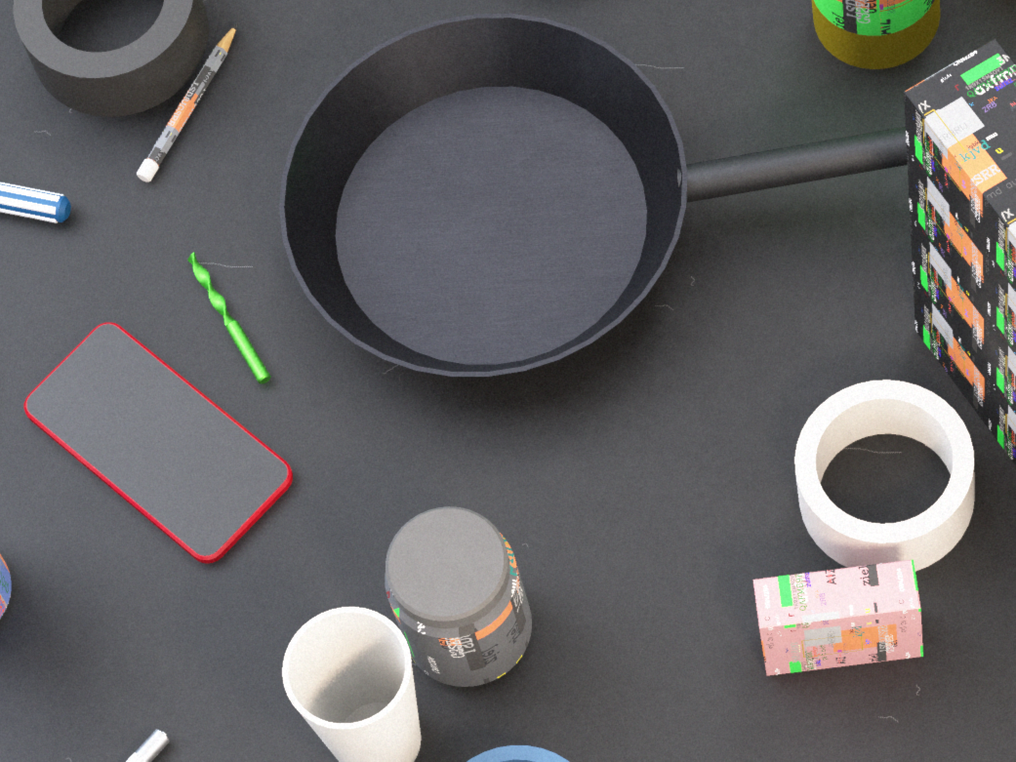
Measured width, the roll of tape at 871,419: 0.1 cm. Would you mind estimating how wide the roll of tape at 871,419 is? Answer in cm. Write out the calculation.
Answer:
0.1 cm can't be right, so I'll go by the picture.
Depth: about 212.9 cm
Edges: (796, 475), (973, 475)
Size in the image = 973 - 796 = 177 px
Focal length: about 3850 px
True size = depth * size in the image / focal length = 212.9 * 177 / 3850 = 9.8 cm
